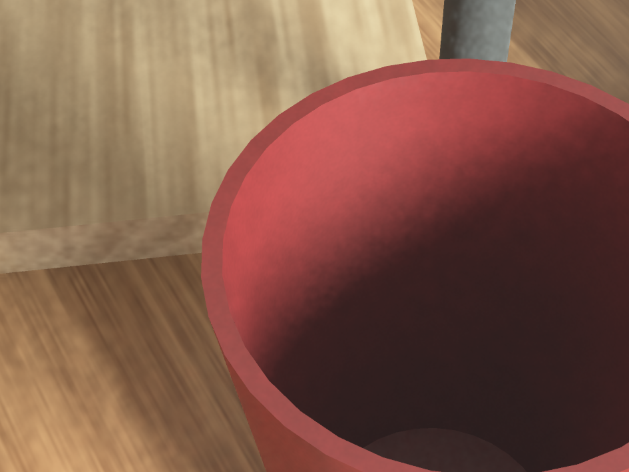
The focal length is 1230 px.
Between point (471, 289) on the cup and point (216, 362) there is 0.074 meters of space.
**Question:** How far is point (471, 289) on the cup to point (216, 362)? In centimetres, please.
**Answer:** 7.4 cm

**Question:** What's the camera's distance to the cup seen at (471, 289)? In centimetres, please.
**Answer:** around 23.6 cm

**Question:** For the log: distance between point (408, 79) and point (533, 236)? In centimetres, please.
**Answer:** around 4.1 cm

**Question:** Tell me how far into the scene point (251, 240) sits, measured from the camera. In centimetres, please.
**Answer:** around 19.4 cm

